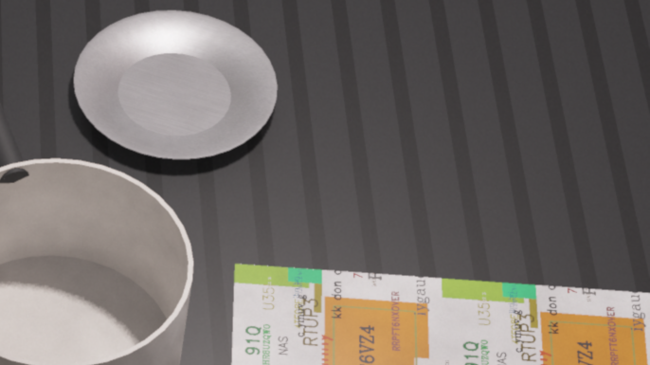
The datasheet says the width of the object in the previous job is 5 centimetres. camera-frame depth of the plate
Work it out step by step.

Physical size: about 14.2 cm
Opposite edges: (74, 84), (276, 84)
Size in the image = 276 - 74 = 202 px
Focal length: about 2910 px
Depth = focal length * physical size / size in the image = 2910 * 14.2 / 202 = 204.6 cm
